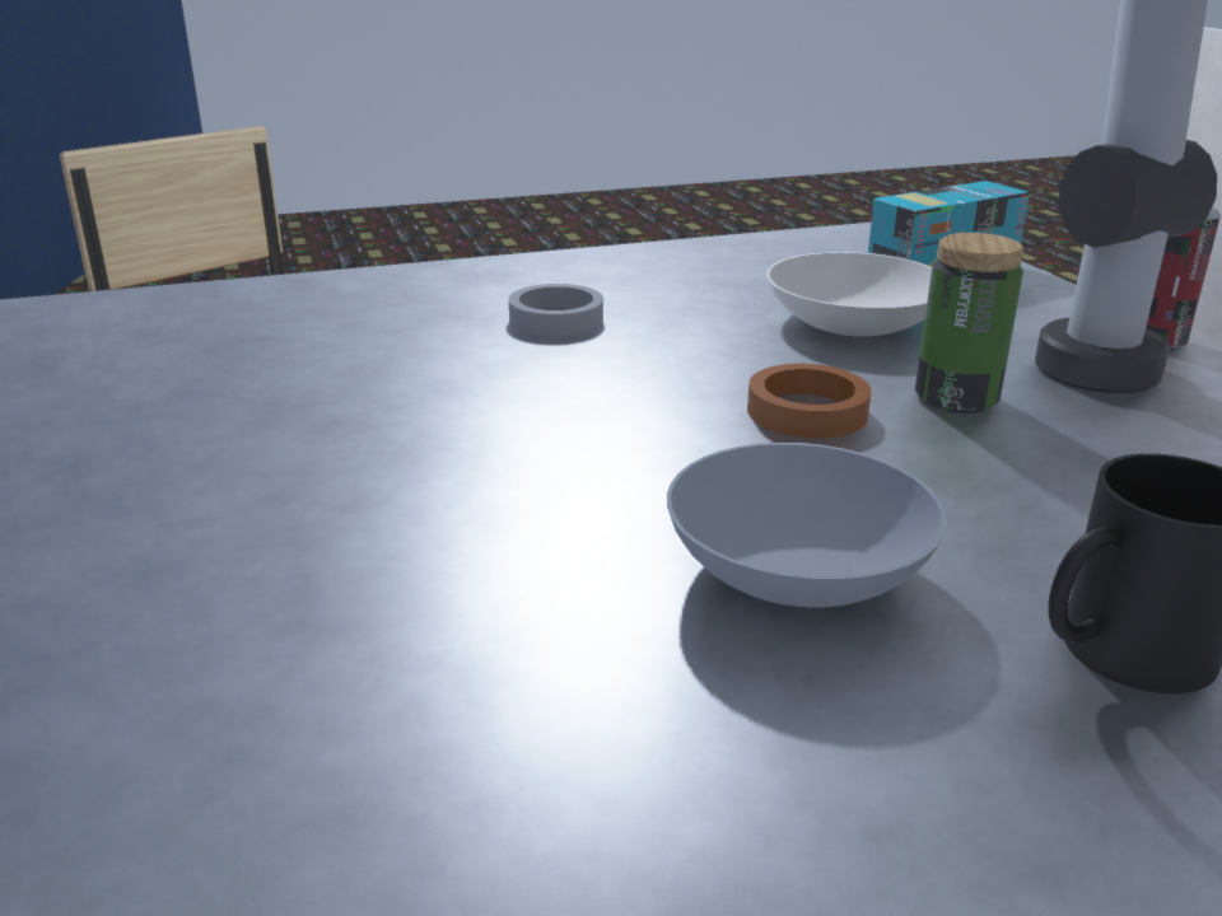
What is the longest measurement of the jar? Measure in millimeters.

149 millimetres

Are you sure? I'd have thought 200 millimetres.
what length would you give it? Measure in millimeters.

149 millimetres

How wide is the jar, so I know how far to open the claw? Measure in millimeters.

68 millimetres

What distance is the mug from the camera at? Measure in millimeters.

574 millimetres

